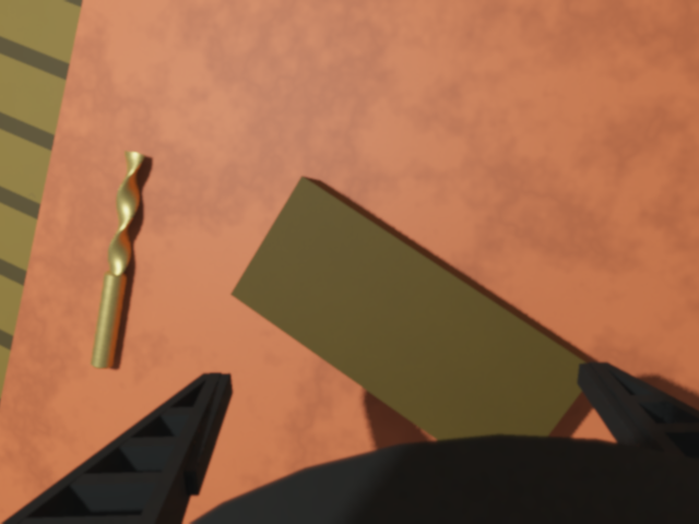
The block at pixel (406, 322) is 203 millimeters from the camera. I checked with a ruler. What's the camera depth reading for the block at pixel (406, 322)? 203 millimeters
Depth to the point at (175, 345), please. About 251 millimeters
